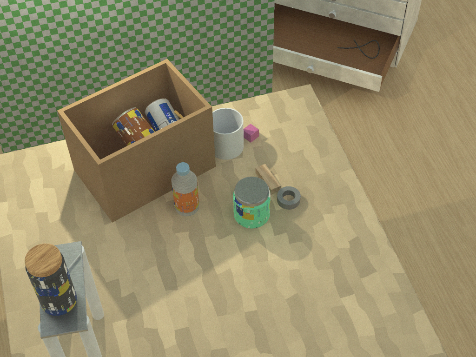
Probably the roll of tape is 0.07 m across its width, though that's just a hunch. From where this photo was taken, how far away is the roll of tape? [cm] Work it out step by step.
True span: about 5.5 cm
Edge pixels: (277, 198), (300, 198)
Apparent span = 300 - 277 = 23 px
Focal length: about 790 px
Distance from the camera = focal length * true span / apparent span = 790 * 5.5 / 23 = 188.9 cm
